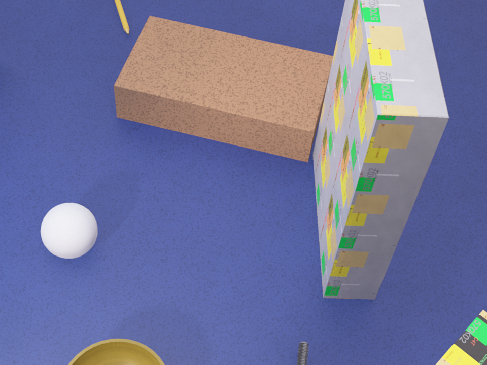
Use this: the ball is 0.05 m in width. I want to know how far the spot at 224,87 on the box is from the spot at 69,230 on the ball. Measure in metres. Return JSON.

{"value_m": 0.23}

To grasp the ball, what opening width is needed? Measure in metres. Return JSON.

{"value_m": 0.05}

